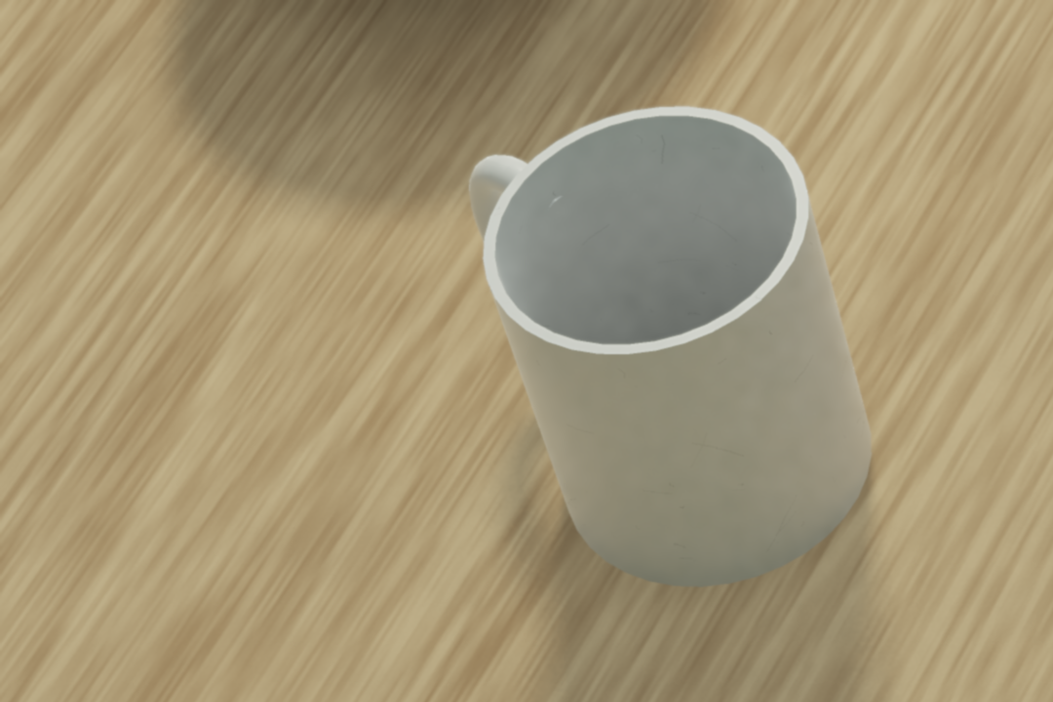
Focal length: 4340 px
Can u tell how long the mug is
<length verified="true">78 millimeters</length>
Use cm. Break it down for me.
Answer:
True size = 7.8 cm (as stated)
Answer: 7.8 cm
